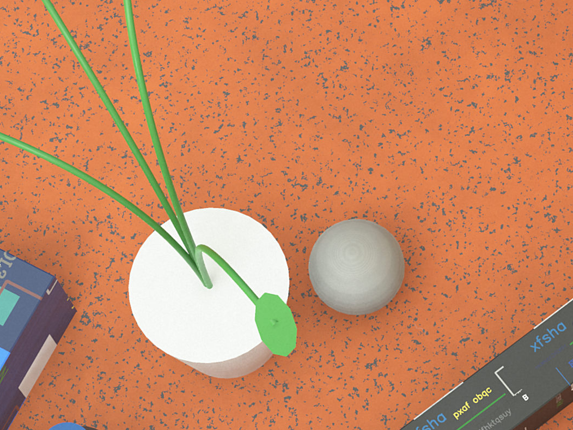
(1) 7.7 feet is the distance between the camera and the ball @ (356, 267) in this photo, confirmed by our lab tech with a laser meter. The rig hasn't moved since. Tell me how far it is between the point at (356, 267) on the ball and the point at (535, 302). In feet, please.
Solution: 0.5 feet.
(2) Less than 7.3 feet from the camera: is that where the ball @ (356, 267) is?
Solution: No.
